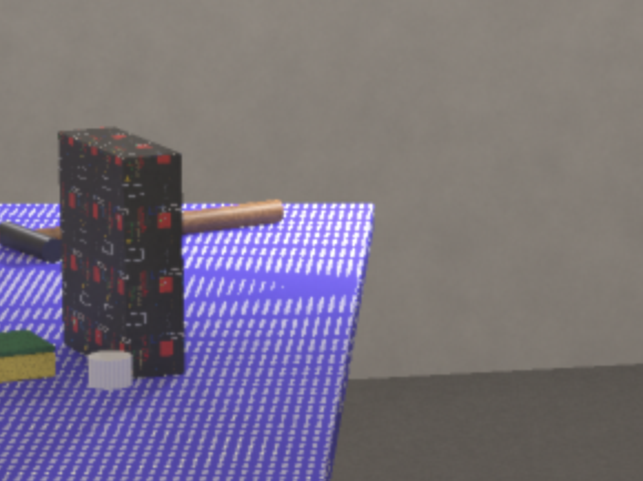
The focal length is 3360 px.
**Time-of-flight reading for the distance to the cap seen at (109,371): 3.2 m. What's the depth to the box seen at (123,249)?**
~3.22 m.

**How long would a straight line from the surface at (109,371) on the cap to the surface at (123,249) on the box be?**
~0.12 m.

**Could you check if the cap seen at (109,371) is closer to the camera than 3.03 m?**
No.

